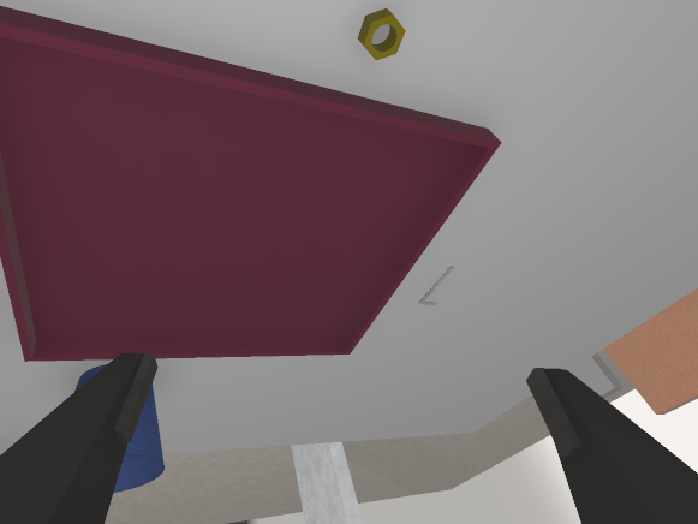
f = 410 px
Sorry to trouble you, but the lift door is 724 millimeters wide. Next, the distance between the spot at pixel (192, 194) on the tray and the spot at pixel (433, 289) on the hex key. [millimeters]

248

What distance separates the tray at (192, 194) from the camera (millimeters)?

247

